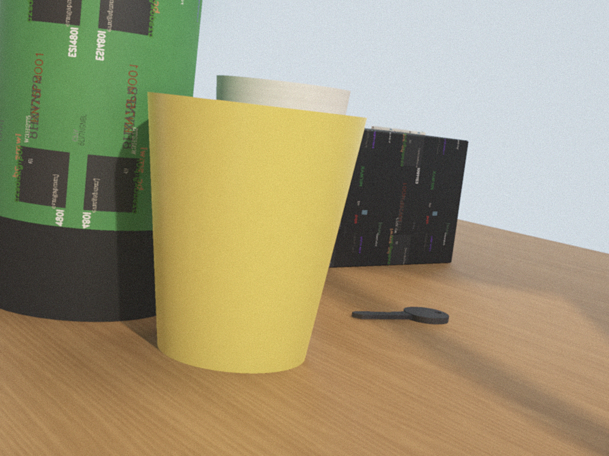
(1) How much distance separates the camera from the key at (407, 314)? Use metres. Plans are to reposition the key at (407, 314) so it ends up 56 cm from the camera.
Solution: about 0.432 meters
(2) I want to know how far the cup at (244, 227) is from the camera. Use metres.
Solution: about 0.299 meters
